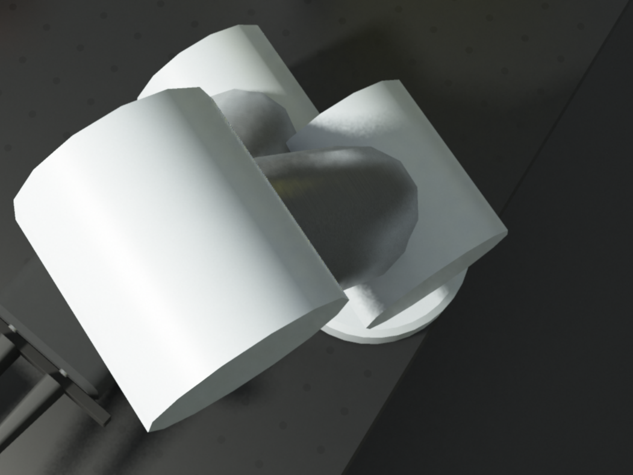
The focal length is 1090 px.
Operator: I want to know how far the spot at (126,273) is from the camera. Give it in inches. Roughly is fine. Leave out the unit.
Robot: 14
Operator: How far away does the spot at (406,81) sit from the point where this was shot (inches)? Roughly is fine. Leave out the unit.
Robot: 27
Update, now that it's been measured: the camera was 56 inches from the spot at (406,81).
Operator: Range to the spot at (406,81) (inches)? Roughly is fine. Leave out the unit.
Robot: 56
